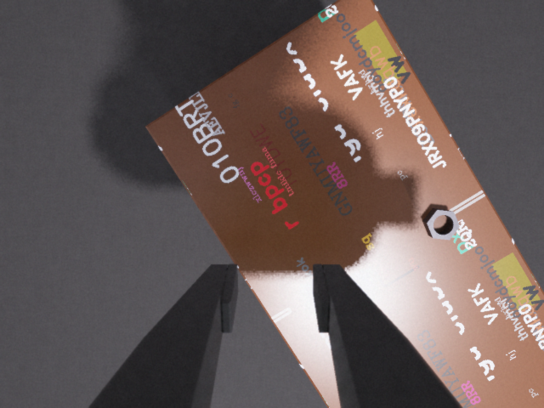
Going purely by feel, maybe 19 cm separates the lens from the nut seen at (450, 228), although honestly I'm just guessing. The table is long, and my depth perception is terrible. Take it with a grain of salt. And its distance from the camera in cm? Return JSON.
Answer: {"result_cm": 15}
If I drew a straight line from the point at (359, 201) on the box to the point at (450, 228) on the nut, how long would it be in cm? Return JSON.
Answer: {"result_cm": 3}
